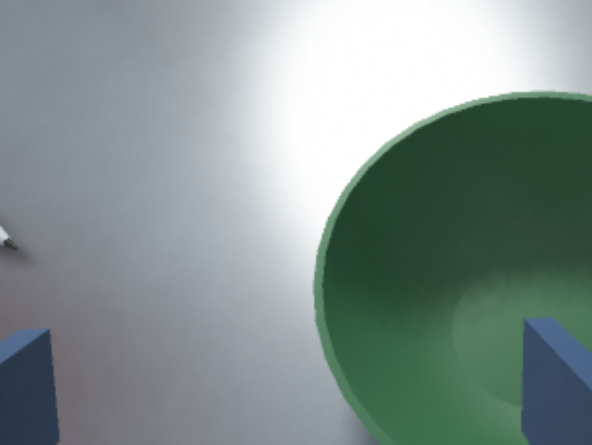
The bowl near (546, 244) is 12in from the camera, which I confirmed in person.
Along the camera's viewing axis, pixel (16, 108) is 18in out.
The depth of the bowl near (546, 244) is 12in.
